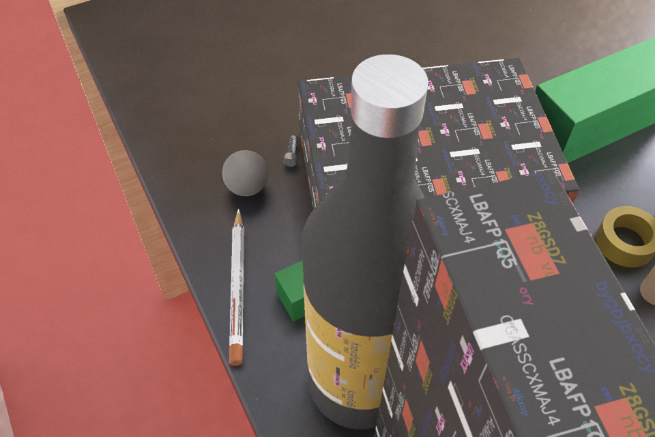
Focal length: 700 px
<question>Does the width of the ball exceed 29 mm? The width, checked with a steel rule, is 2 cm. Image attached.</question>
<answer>no</answer>
